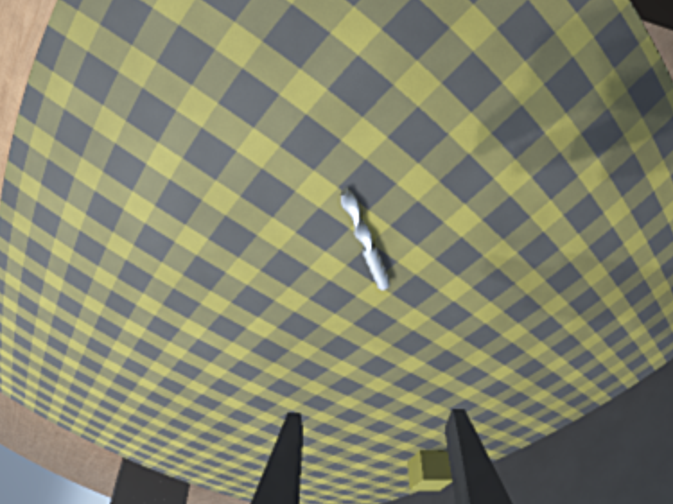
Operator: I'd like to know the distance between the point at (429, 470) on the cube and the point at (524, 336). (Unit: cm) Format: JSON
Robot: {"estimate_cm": 21}
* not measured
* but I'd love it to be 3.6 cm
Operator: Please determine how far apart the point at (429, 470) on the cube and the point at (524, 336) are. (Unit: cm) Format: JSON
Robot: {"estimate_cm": 21}
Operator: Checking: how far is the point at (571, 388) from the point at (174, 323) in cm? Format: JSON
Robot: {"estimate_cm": 36.9}
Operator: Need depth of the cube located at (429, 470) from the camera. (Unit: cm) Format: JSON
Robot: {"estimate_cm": 39.6}
